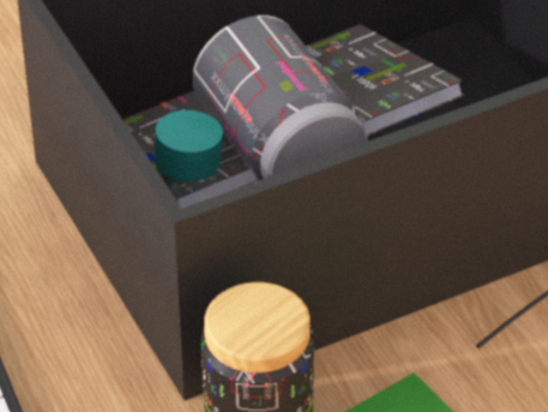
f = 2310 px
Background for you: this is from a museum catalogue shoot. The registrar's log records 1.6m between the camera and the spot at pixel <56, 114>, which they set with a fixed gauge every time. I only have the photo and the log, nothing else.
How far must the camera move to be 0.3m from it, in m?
It works out to 1.3m.

